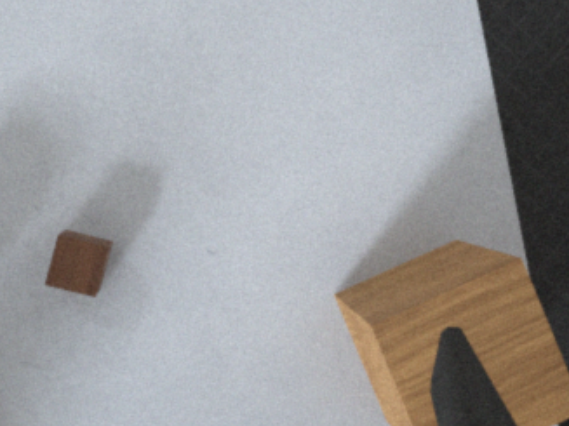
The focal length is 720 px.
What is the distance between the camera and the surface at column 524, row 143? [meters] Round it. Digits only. 0.28
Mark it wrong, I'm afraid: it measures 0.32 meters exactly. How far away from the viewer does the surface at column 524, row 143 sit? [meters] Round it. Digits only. 0.32
